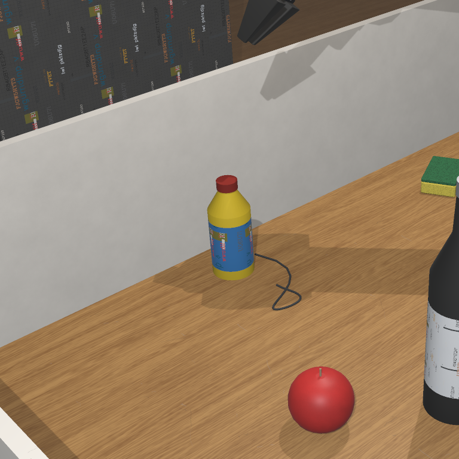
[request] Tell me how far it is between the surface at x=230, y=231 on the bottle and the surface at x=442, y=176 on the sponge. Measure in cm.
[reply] They're about 42 centimeters apart.
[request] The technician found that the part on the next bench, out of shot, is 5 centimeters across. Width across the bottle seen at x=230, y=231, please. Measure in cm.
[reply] My estimate is 6 centimeters.
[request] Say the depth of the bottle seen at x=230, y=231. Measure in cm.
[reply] 129 centimeters, roughly.
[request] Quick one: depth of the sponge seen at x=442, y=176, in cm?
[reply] The camera is 154 centimeters from the sponge seen at x=442, y=176.
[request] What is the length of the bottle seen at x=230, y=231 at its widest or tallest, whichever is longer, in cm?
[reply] Roughly 16 centimeters.
